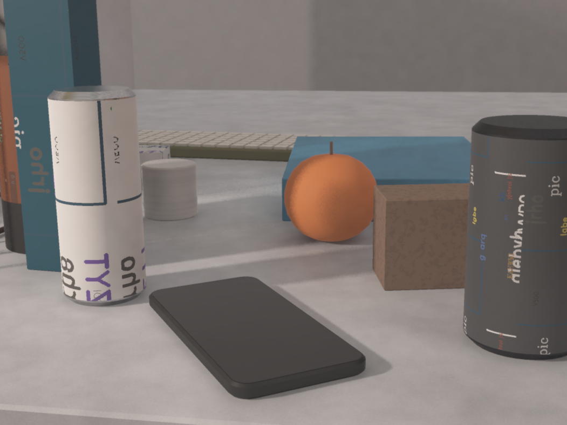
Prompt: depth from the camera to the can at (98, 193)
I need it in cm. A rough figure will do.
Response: around 49 cm

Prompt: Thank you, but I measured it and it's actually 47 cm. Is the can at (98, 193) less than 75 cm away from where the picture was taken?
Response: yes

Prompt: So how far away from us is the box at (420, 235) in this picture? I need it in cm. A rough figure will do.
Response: around 50 cm

